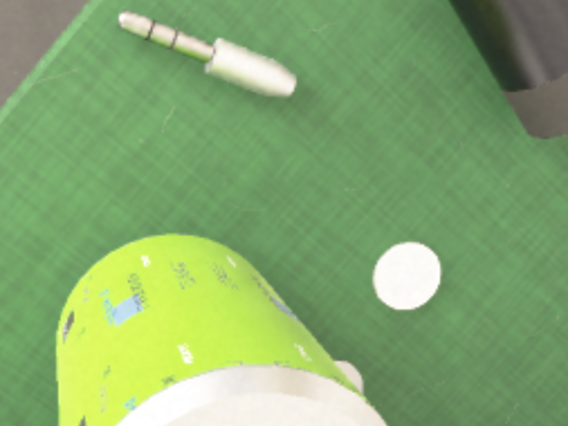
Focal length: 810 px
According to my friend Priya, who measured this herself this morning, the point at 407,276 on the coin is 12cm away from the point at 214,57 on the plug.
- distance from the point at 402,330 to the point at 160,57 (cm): 15
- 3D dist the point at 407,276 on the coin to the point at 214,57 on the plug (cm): 12
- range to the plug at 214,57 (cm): 28.3
